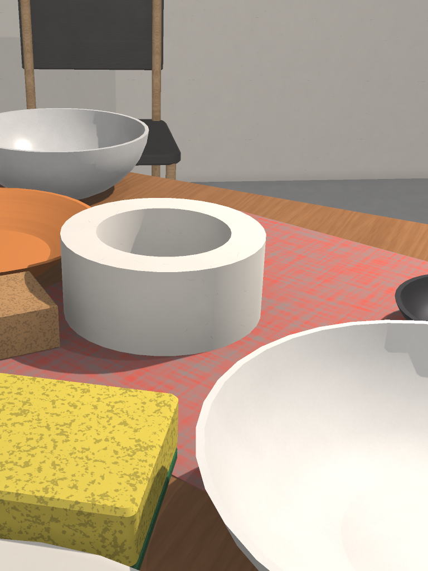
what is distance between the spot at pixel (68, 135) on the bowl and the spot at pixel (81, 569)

Roughly 51.1 centimeters.

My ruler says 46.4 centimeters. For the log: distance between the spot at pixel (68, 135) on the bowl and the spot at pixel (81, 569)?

Using the given value, 46.4 centimeters.

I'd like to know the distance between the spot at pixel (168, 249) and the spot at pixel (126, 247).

I get 2.4 centimeters.

